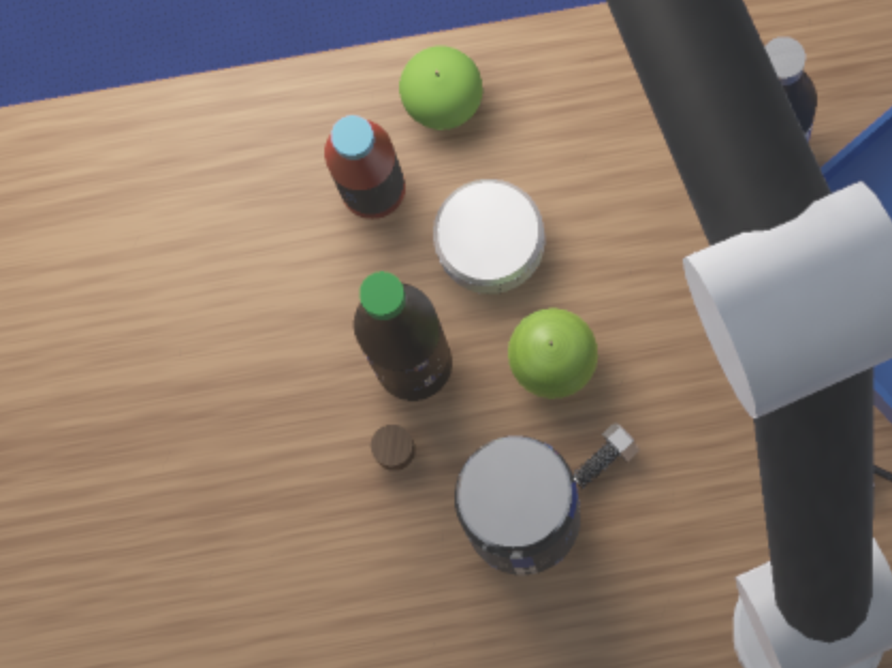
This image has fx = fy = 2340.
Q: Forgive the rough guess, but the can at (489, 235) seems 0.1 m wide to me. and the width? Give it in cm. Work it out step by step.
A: Depth ≈ 179.6 cm
Endpoints: (434, 236), (543, 236)
Size in the image = 543 − 434 = 109 px
True size = depth × size in the image ÷ focal length = 179.6 × 109 ÷ 2340 = 8.4 cm
